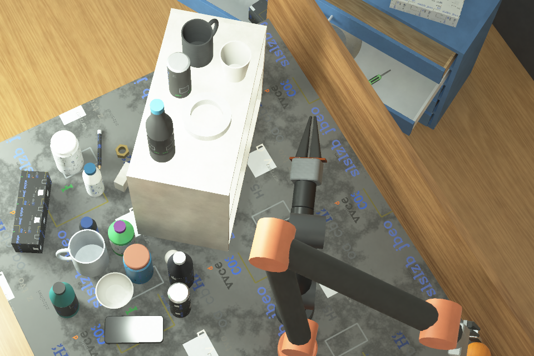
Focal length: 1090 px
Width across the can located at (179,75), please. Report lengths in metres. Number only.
0.05

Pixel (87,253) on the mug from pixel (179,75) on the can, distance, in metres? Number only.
0.61

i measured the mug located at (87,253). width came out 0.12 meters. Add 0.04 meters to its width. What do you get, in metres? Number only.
0.16

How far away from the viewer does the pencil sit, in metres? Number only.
2.95

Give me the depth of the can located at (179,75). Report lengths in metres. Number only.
2.5

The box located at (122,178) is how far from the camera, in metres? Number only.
2.89

